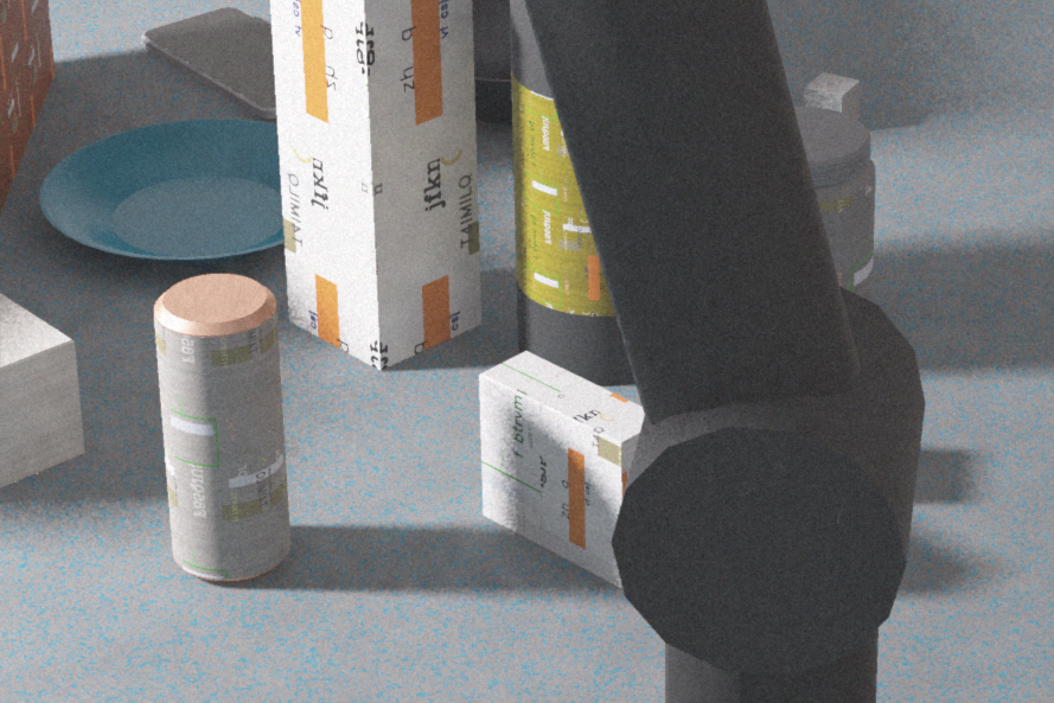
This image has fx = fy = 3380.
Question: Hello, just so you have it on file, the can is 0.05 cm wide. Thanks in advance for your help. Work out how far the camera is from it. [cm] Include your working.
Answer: 0.05 cm can't be right, so I'll go by the picture.
Actual span ≈ 5.2 cm
Edge pixels: (163, 432), (282, 424)
Span in the image = √((282 - 163)² + (432 - 424)²) = 119 px
Depth = focal length × actual span / span in the image = 3380 × 5.2 / 119 = 147.7 cm
